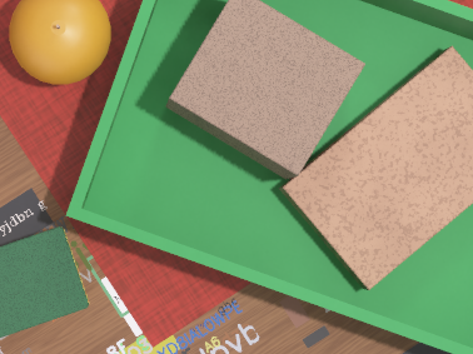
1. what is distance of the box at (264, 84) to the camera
approx. 118 cm
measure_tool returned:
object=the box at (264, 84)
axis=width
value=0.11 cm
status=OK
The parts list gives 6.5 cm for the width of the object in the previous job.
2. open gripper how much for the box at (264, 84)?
0.11 cm can't be right. It looks like about 11.5 cm.
